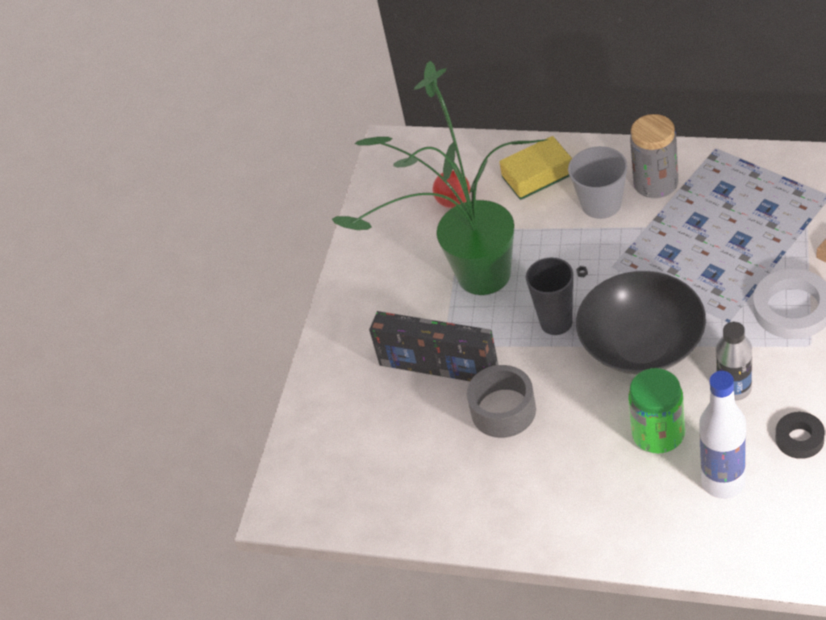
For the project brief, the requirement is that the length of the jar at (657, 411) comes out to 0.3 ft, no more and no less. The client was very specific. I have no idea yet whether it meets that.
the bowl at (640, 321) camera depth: 7.8 ft
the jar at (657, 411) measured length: 0.4 ft
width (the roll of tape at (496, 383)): 0.3 ft
